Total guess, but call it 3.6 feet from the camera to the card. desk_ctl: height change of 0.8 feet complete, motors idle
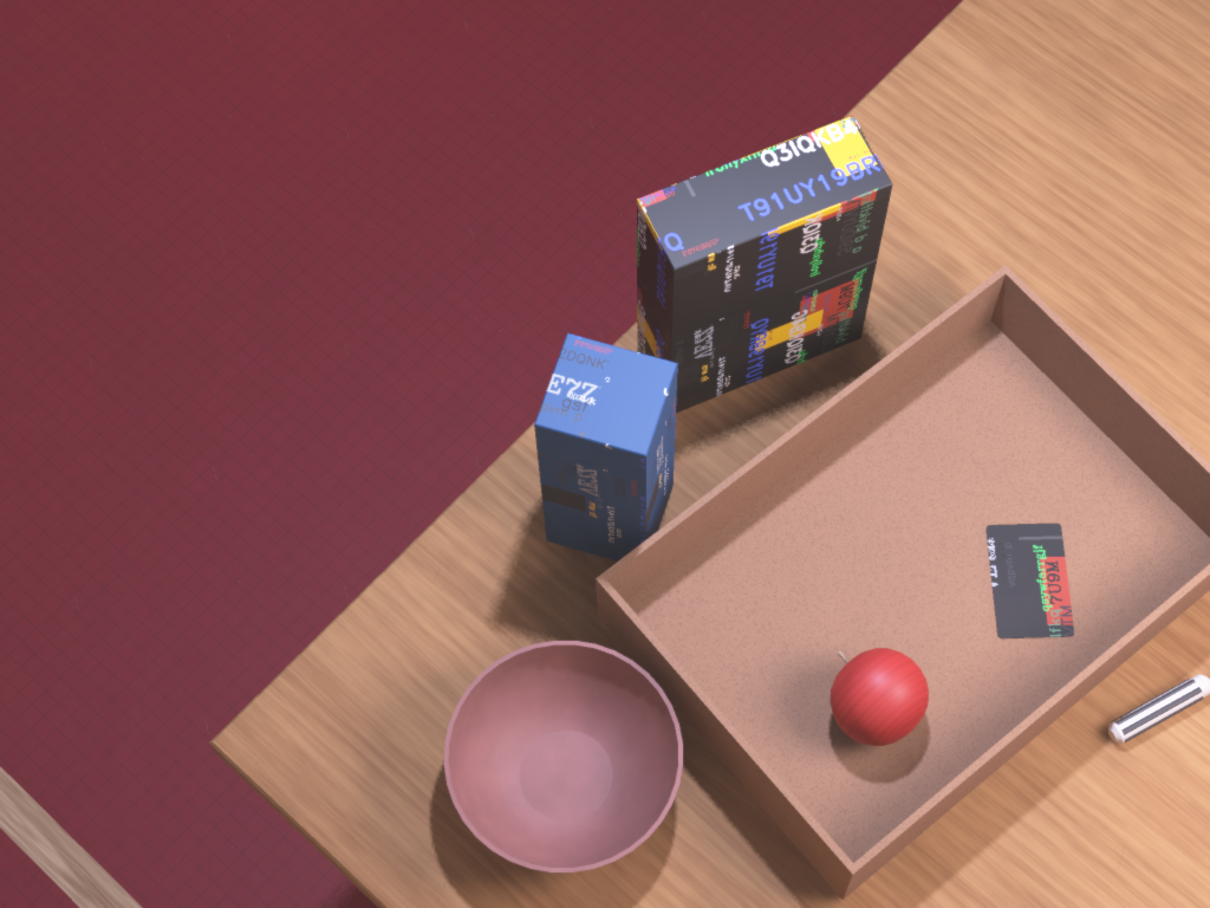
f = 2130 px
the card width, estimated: 0.2 feet.
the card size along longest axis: 0.3 feet.
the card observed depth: 5 feet.
